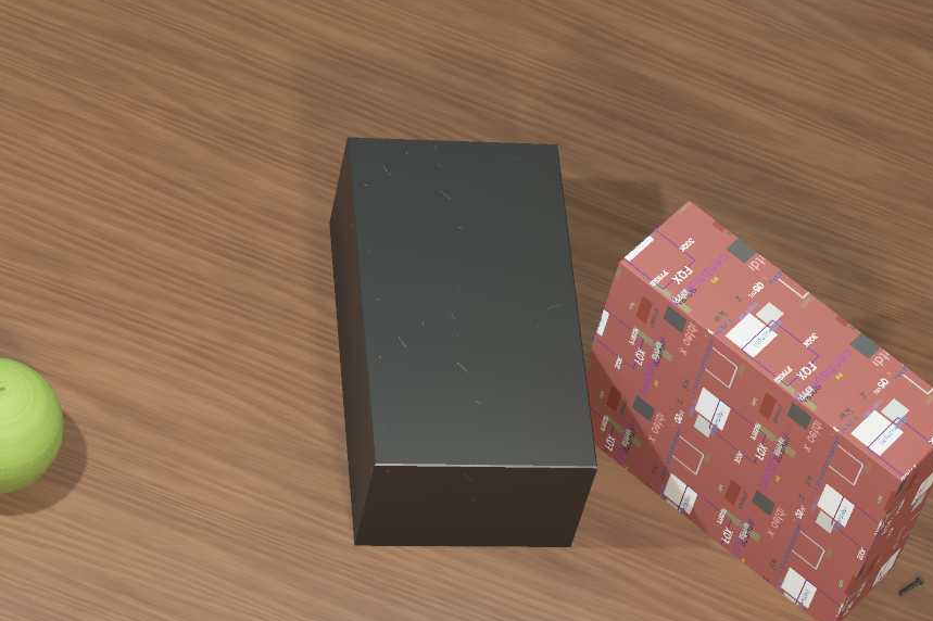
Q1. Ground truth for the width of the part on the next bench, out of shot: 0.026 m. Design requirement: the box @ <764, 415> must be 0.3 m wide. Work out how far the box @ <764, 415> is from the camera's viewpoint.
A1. approximately 2 m

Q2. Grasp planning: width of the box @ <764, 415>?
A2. approximately 0.2 m

